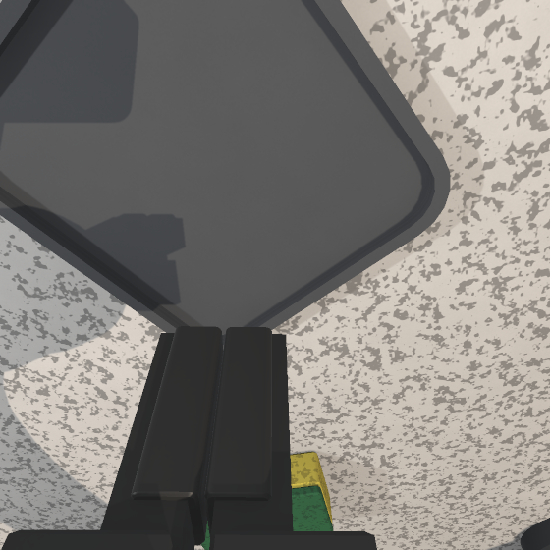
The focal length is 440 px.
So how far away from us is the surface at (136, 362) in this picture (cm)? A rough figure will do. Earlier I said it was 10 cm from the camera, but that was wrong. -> ~24 cm.
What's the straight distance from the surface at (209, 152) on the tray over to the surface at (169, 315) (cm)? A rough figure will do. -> ~9 cm.
